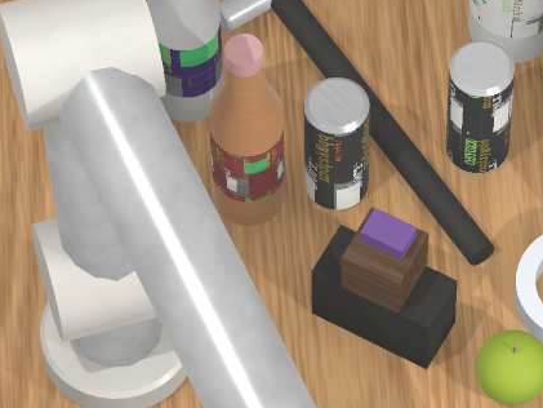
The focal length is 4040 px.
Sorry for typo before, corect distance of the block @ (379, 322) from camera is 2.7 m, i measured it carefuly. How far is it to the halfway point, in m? 1.35 m
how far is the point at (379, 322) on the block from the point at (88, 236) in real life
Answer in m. 0.24 m
